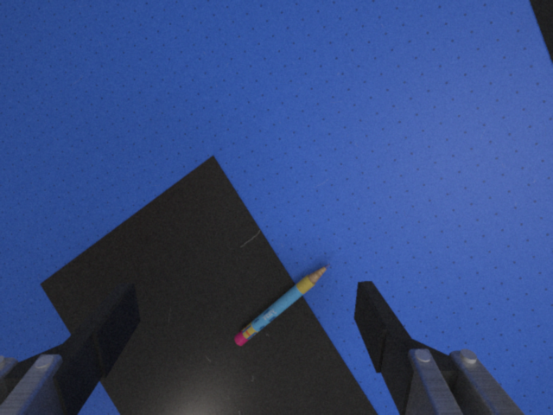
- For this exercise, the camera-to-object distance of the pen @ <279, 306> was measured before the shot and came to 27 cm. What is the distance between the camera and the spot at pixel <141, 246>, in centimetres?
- ~30.7 cm
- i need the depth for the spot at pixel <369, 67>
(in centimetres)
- ~24.2 cm
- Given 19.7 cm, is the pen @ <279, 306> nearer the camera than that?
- no
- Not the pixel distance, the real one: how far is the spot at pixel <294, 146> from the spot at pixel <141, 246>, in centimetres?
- ~18.9 cm
